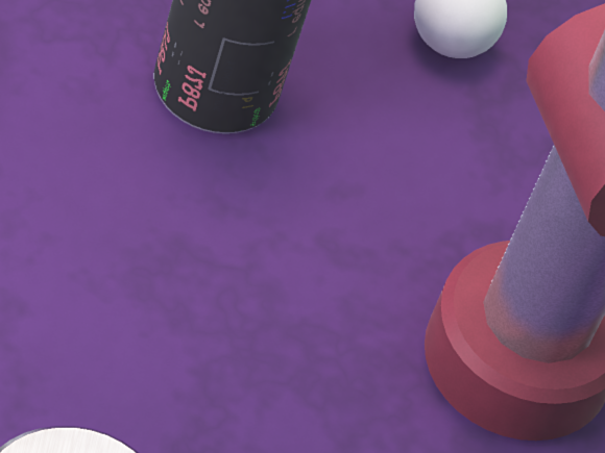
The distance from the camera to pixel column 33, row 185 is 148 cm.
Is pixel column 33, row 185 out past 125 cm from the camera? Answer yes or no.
Yes.
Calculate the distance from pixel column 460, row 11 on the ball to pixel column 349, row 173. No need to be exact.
I get 11 cm.
